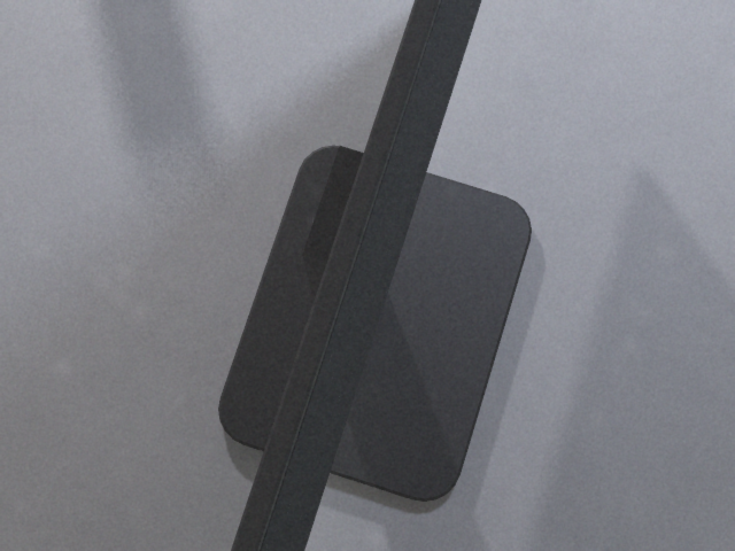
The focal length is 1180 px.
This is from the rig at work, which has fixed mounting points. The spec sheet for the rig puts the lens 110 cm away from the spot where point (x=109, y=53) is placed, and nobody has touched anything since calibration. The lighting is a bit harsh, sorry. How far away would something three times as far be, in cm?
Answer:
330 cm.
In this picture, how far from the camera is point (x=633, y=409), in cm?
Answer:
103.4 cm.
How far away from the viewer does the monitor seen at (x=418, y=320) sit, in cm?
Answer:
103.6 cm.
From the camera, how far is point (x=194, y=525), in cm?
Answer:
101.3 cm.
